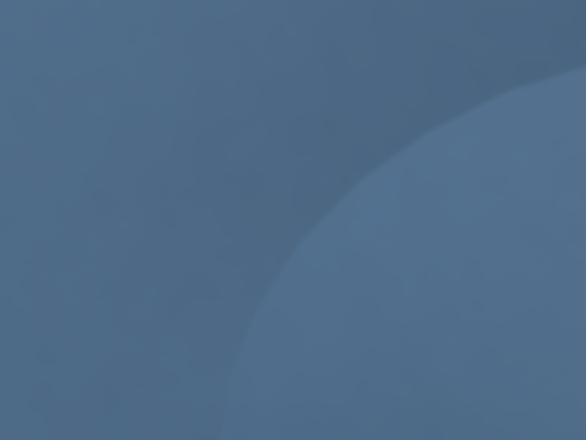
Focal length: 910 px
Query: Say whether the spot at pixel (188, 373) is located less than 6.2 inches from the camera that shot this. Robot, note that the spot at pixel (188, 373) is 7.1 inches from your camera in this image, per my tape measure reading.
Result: no
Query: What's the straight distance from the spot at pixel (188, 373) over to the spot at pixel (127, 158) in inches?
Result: 1.8
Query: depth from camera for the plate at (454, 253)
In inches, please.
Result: 6.6
